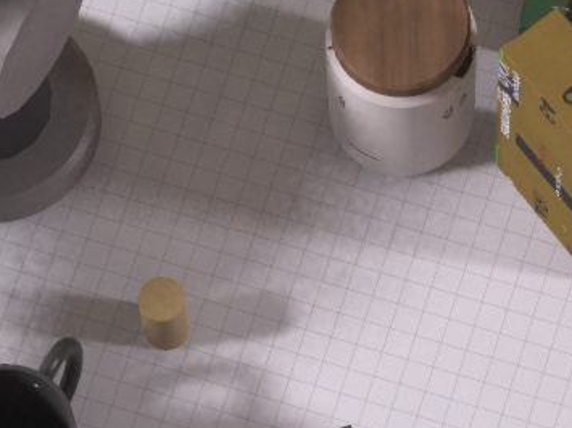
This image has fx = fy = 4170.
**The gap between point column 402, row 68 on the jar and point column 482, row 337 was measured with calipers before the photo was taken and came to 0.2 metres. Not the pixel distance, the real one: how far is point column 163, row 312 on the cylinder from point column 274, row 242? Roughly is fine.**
approximately 0.1 metres

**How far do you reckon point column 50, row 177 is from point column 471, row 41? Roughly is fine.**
approximately 0.3 metres

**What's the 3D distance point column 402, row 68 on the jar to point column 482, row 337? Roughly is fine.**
0.2 metres

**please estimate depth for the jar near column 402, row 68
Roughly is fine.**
approximately 2.5 metres

